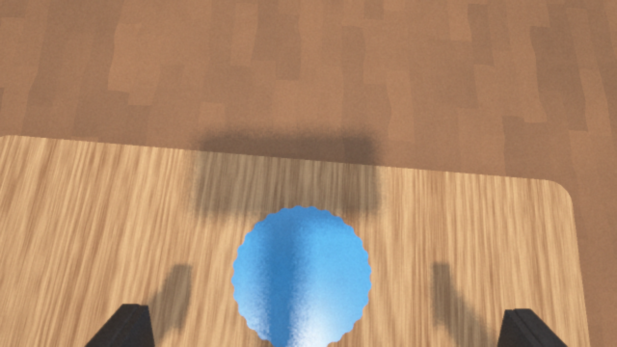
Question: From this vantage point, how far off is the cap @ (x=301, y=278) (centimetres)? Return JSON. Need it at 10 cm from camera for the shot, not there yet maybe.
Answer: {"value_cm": 11}

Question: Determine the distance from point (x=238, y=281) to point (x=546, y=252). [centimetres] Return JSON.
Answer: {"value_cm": 12}

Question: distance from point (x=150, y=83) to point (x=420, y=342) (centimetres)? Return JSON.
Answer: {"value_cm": 15}

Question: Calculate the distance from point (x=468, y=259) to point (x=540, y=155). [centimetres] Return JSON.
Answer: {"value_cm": 5.9}

